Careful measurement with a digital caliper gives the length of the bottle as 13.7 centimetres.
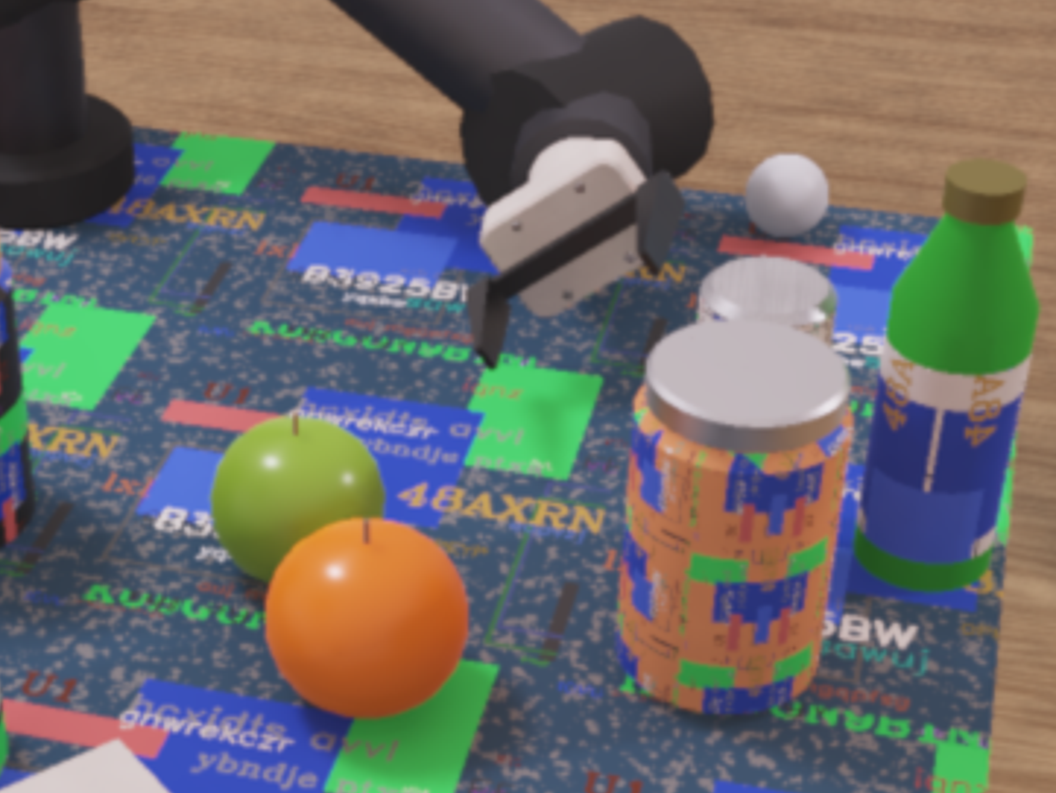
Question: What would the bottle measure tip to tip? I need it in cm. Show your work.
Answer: Real span = 13.7 cm, as given
No estimate is needed, so the answer is 13.7 cm.
